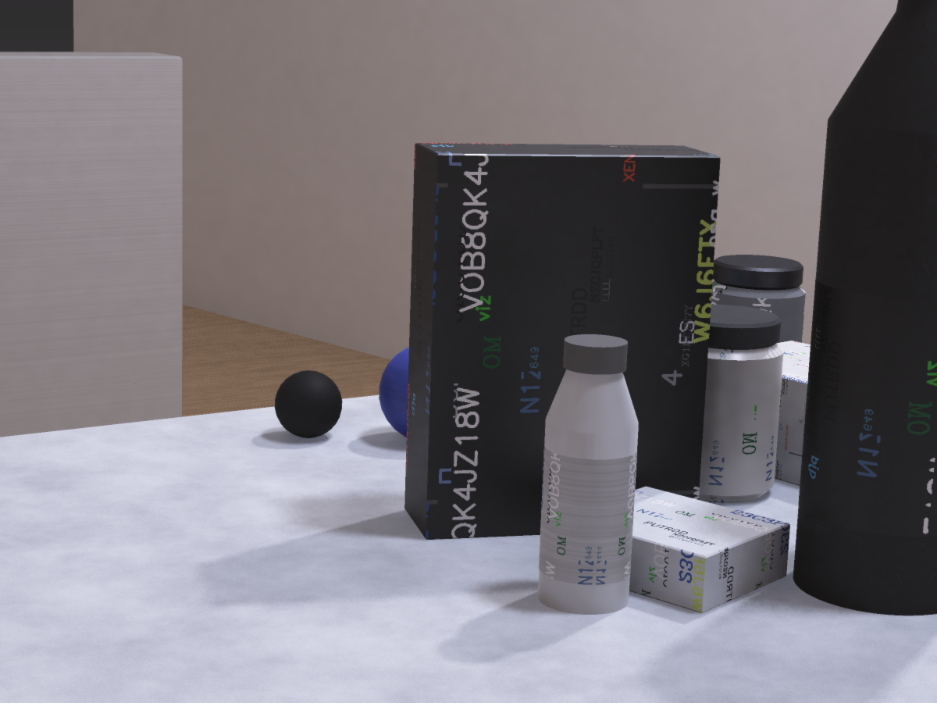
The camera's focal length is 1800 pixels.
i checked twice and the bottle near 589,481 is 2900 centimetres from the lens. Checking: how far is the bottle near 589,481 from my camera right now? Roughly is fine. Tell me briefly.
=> About 84 centimetres, going by the photo. Is 2900 centimetres a typo?
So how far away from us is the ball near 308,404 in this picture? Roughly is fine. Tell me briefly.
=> About 113 centimetres.
